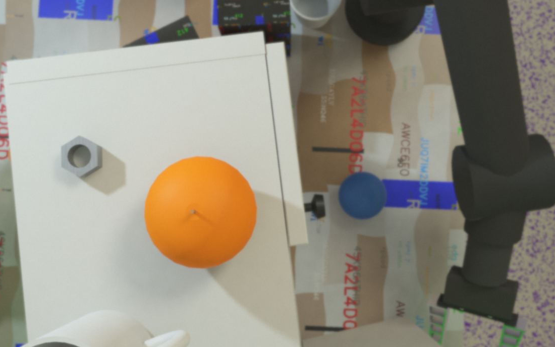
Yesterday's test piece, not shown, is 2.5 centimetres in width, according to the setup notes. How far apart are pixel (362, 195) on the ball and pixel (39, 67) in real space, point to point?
approx 51.6 centimetres
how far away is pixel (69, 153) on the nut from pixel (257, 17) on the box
Straight line: 39.4 centimetres.
